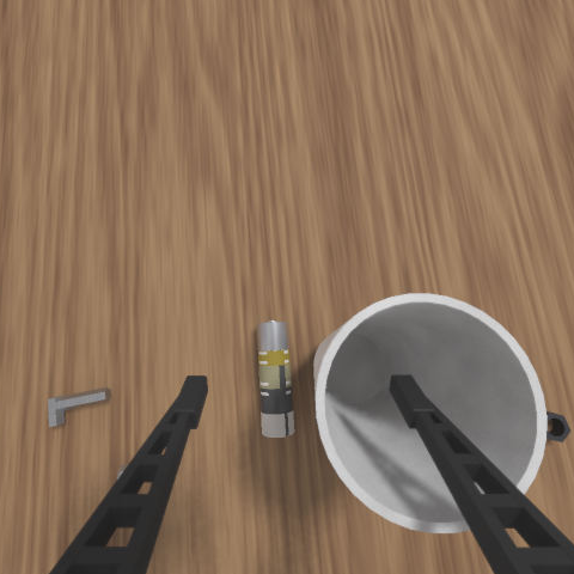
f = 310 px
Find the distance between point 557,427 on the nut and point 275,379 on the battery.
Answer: Roughly 7.3 inches.
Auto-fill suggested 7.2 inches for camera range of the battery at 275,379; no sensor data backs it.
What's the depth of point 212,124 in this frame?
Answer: Roughly 9.6 inches.
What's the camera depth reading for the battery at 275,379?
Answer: Roughly 7.7 inches.
